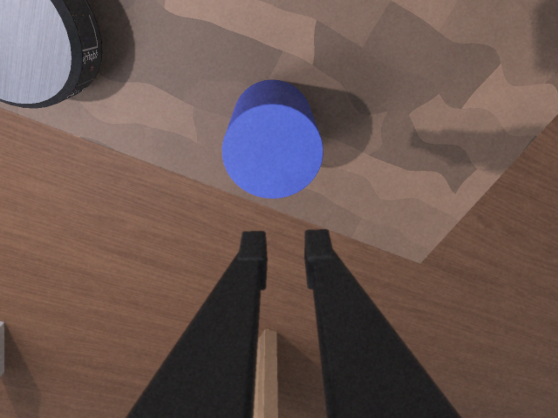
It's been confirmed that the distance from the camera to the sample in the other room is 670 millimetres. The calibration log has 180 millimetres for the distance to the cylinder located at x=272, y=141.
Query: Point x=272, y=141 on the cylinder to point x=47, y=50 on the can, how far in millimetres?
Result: 136 millimetres
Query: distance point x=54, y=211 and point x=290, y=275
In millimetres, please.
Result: 935 millimetres
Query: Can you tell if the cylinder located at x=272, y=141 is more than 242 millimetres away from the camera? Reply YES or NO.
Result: NO
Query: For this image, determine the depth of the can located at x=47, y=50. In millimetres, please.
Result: 180 millimetres
